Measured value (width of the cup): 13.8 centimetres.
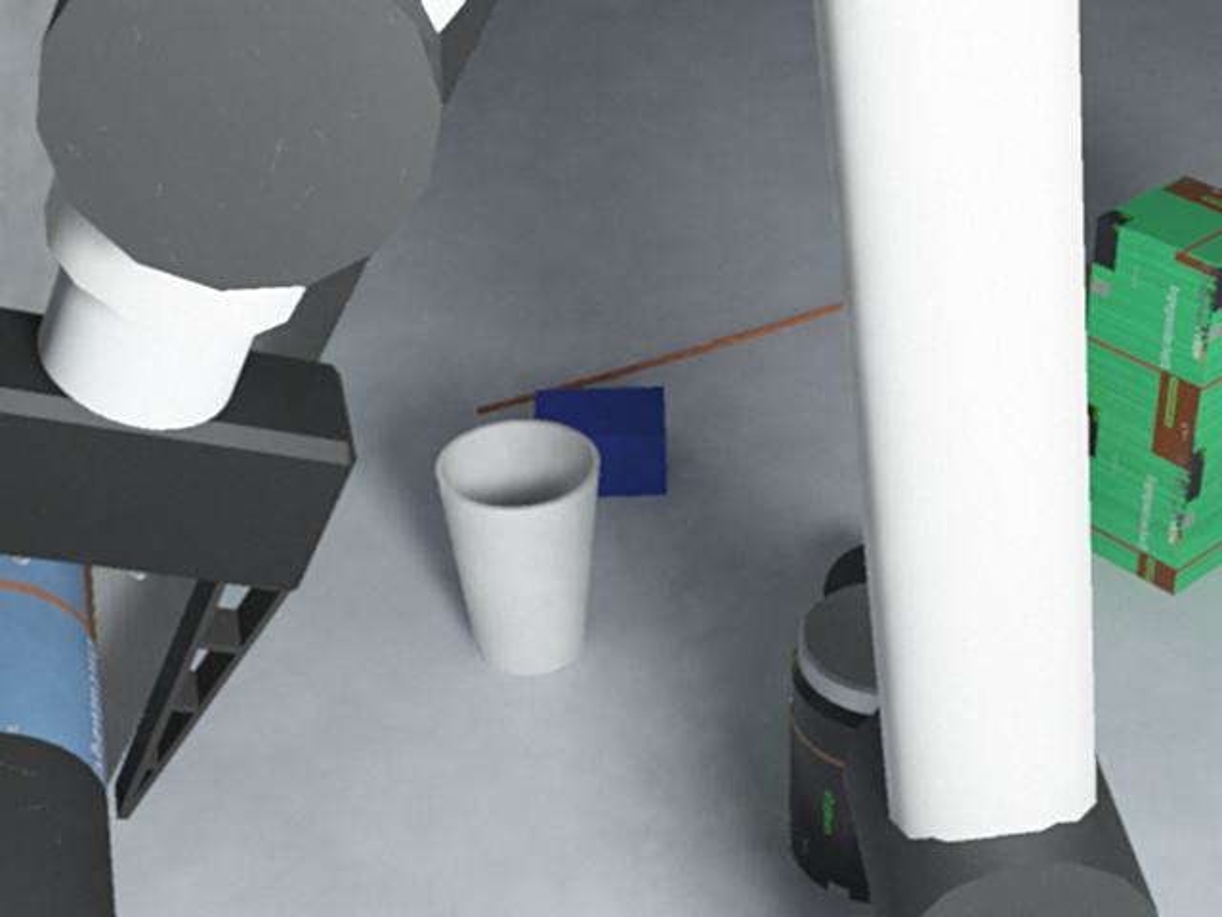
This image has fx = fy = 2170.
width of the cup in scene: 13.8 centimetres.
